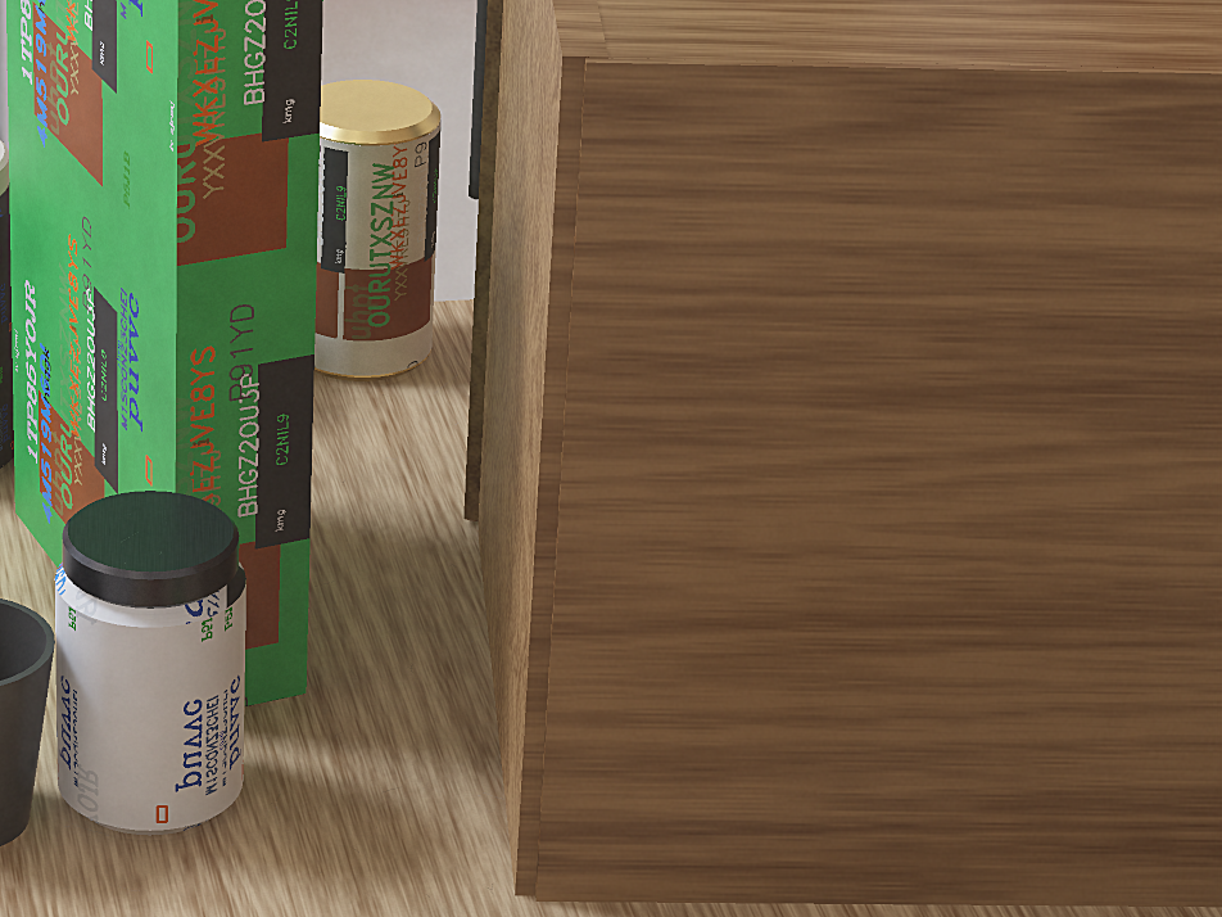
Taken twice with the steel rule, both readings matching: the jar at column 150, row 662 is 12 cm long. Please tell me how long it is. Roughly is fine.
It's 12 cm, as stated.
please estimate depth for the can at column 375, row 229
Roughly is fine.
It's 165 cm away.
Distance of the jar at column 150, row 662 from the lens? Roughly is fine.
Depth: 133 cm.
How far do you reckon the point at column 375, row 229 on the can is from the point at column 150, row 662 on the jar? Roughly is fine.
It comes to 37 cm.
